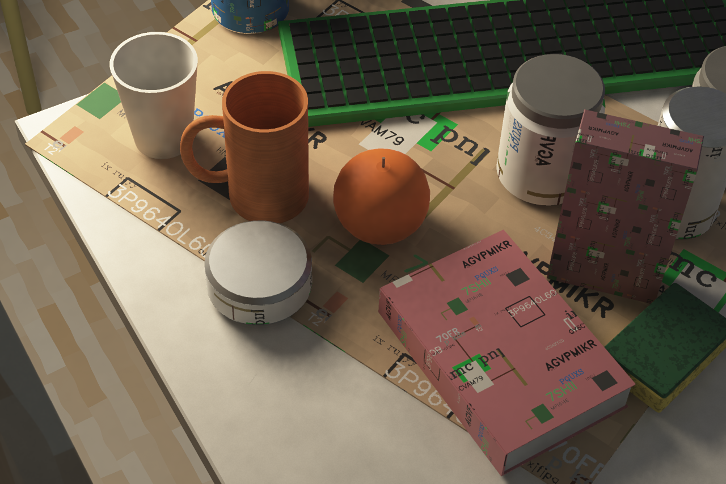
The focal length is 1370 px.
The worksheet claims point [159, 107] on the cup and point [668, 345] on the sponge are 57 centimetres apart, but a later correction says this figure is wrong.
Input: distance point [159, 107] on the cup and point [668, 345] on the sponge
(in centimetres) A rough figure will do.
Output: 45 centimetres
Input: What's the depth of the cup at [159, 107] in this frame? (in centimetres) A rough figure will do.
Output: 113 centimetres
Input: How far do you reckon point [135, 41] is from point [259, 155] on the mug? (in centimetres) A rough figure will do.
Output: 17 centimetres
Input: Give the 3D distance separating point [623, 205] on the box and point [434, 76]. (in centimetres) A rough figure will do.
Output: 28 centimetres
